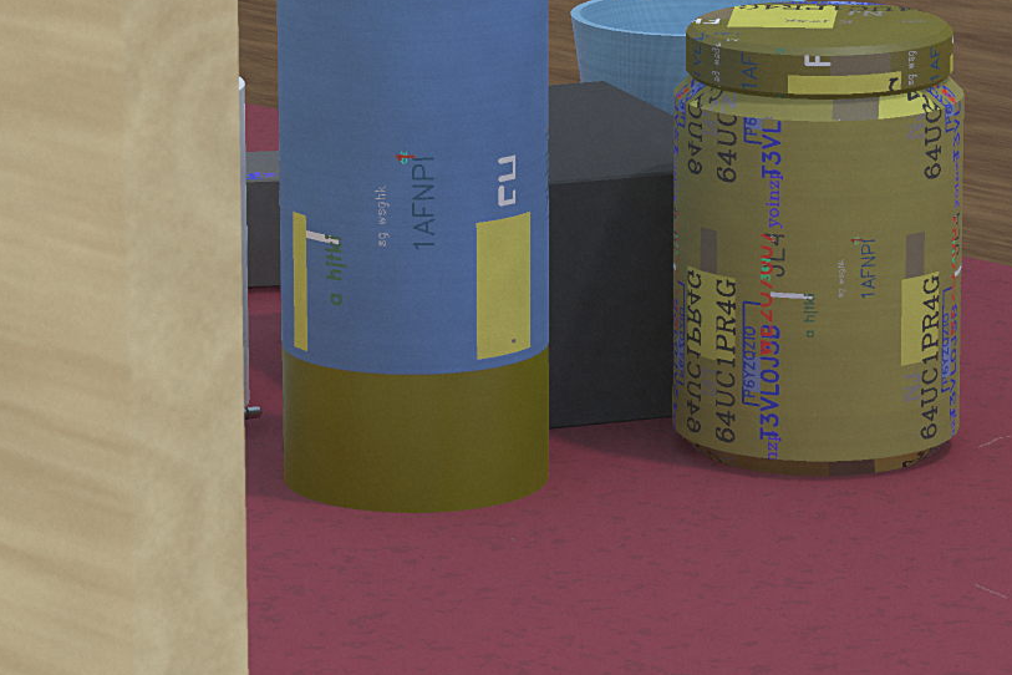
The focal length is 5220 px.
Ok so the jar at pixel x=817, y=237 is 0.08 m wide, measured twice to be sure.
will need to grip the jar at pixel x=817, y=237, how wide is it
0.08 m
